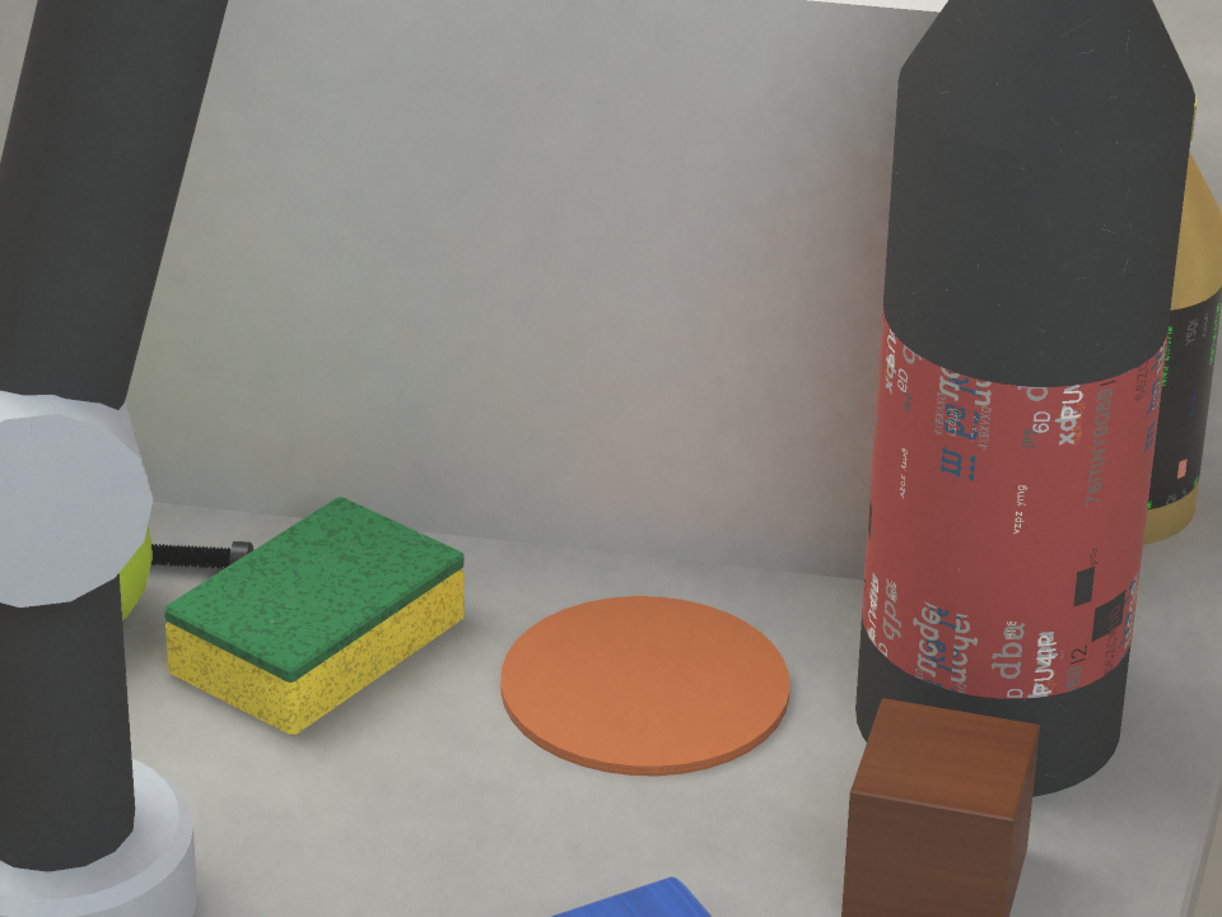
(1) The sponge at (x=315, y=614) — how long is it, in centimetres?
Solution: 9.5
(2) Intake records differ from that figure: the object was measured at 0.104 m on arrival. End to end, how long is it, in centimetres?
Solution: 10.4
